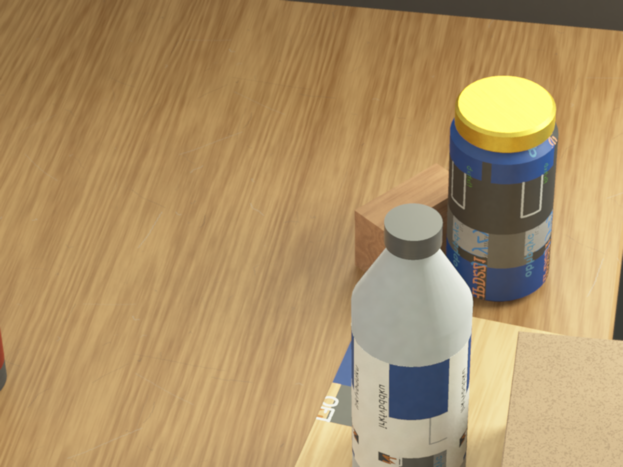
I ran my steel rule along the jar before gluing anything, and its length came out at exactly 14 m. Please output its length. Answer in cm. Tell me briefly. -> Roughly 13.9cm. The 14 m figure must have the wrong number or unit.
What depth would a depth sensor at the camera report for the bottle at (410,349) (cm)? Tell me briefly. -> 116.3cm.
